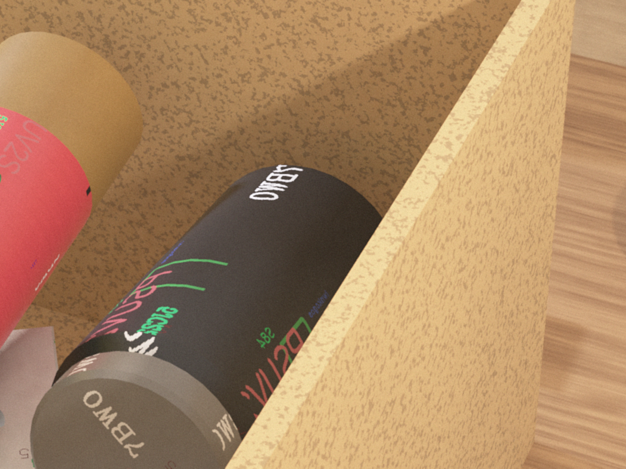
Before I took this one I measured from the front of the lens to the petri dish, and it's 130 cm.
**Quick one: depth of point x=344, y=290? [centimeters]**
63.9 cm

